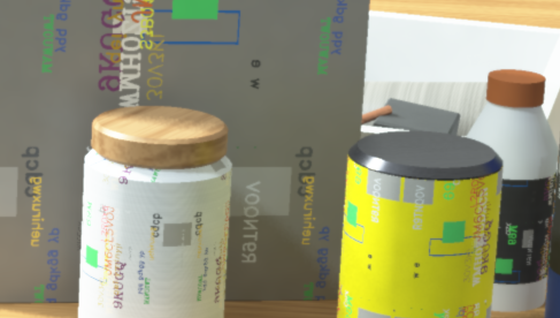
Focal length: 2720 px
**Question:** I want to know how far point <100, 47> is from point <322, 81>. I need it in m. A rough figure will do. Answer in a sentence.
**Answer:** That's roughly 0.1 metres.

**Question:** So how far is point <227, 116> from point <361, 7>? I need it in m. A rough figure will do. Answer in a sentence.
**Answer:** It's about 0.1 metres.

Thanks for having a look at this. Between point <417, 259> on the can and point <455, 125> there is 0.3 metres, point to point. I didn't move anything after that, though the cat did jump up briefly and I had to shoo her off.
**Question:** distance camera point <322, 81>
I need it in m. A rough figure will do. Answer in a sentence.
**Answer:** It's 1.4 metres away.

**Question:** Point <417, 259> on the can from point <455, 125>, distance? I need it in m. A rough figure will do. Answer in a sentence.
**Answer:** You said it's 0.3 metres.

